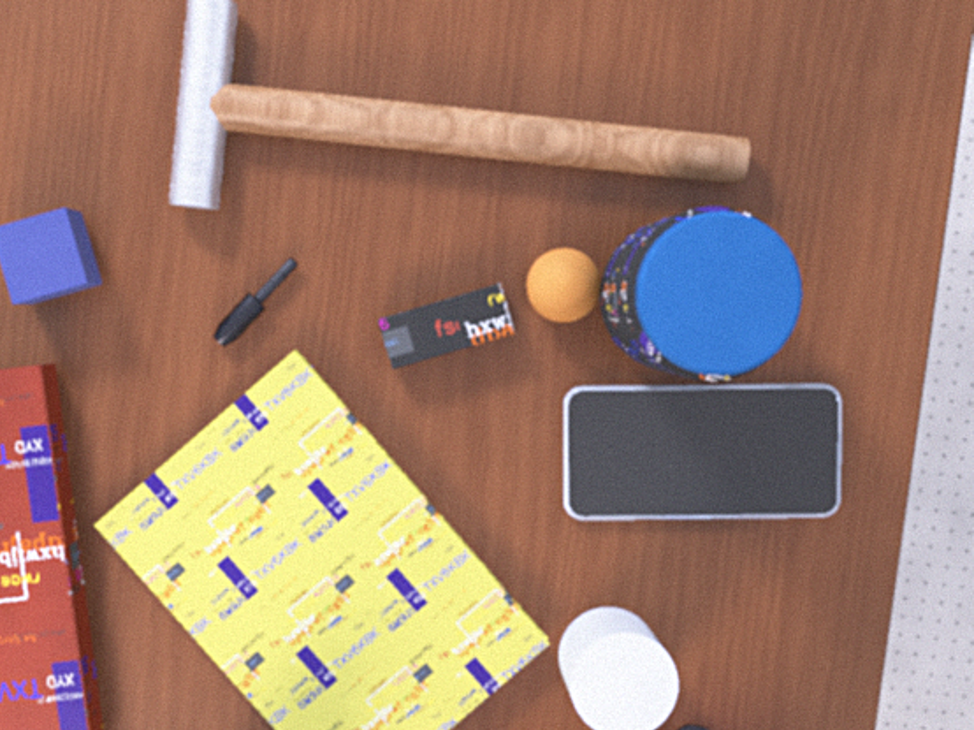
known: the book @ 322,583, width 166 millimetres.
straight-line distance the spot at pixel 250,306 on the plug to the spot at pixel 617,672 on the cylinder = 313 millimetres
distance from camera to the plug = 980 millimetres
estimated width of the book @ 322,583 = 166 millimetres
